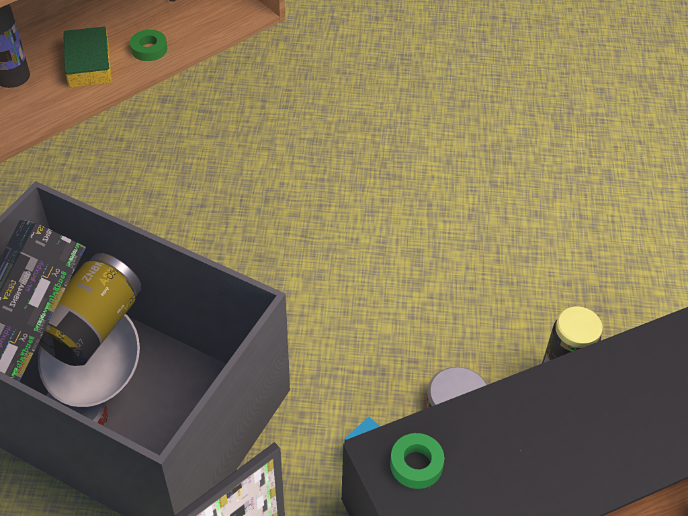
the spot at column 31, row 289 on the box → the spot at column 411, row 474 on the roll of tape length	48.5 centimetres
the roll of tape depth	114.5 centimetres
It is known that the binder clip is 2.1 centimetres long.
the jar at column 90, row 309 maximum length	14.5 centimetres
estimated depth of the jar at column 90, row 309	125.3 centimetres
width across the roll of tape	6 centimetres
